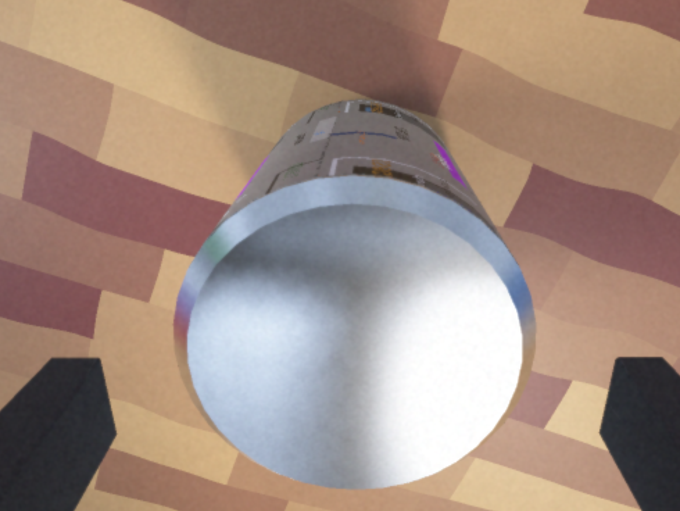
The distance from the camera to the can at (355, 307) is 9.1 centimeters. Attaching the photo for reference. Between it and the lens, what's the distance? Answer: Depth: 9.1 centimeters.
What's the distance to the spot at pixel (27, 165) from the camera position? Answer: The depth is 18.3 centimeters.
